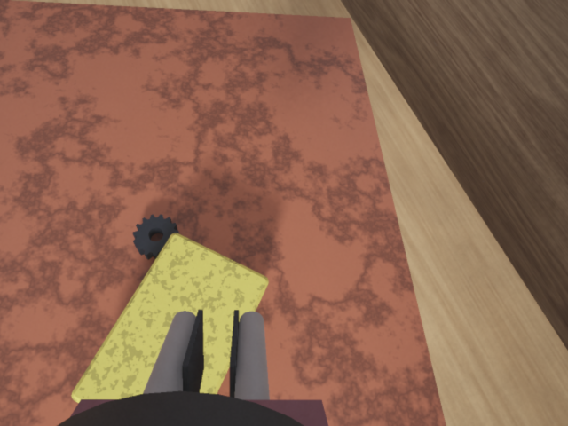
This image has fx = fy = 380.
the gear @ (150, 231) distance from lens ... 24.1 cm
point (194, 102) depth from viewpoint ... 30.2 cm
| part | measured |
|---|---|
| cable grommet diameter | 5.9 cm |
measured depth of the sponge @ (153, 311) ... 19.2 cm
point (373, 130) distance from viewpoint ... 32 cm
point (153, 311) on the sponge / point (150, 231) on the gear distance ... 6.6 cm
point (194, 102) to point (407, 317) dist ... 22.7 cm
